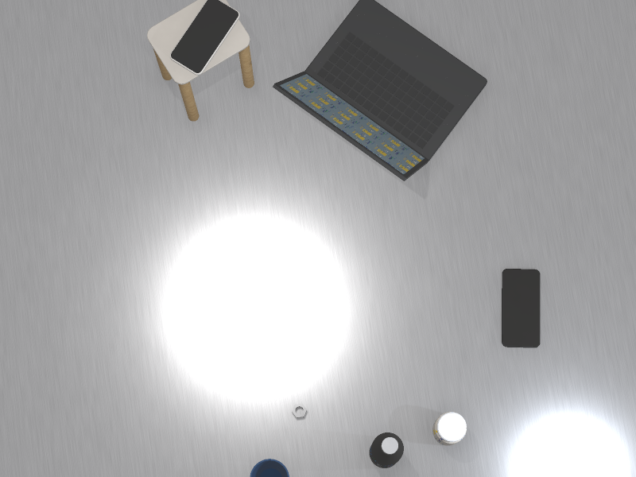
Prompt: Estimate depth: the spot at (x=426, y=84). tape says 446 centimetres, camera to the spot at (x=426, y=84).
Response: 446 centimetres

